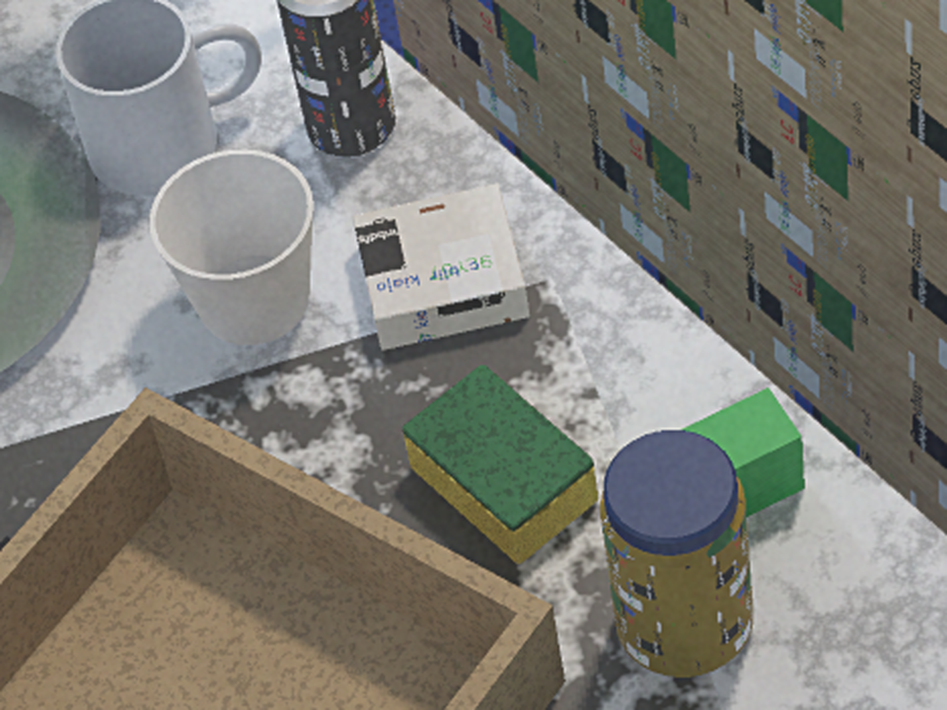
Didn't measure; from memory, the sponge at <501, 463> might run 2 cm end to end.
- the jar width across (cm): 7
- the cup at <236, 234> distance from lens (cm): 189
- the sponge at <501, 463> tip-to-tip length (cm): 10
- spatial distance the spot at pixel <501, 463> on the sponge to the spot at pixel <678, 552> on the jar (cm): 17
